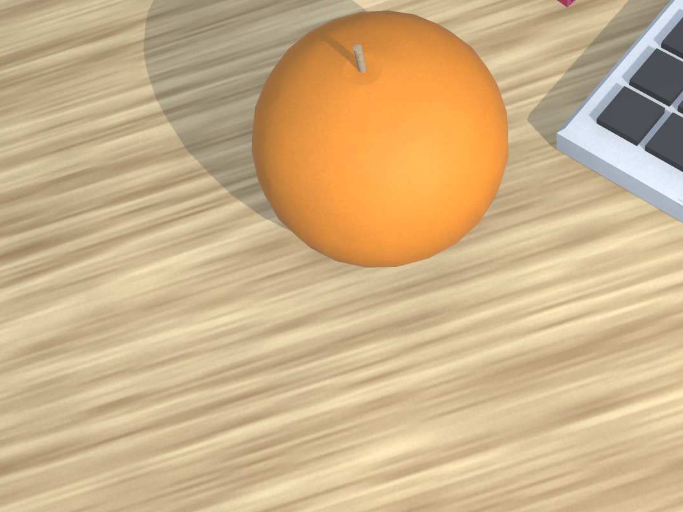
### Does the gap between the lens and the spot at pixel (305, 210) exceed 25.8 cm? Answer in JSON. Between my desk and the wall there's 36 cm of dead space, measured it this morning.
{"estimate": true}

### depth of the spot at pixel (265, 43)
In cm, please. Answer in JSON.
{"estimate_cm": 46.1}

